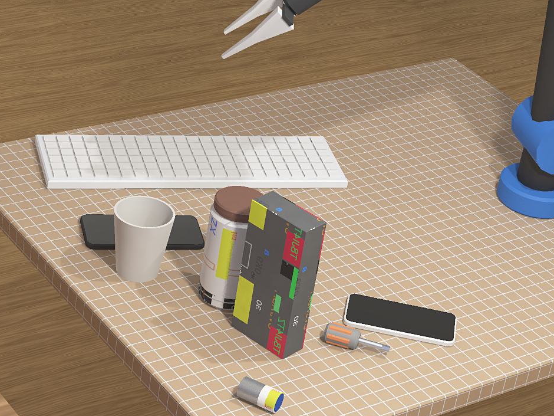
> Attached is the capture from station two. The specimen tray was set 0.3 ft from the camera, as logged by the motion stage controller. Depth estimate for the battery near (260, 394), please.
~6.7 ft.
